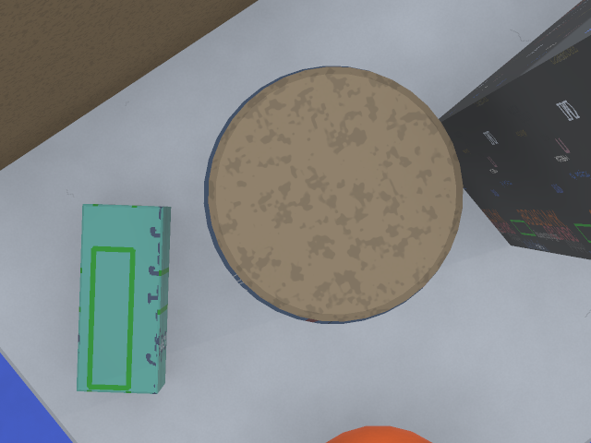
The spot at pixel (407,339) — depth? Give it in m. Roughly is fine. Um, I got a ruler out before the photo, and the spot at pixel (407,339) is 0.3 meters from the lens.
0.3
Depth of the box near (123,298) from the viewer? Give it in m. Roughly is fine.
0.28
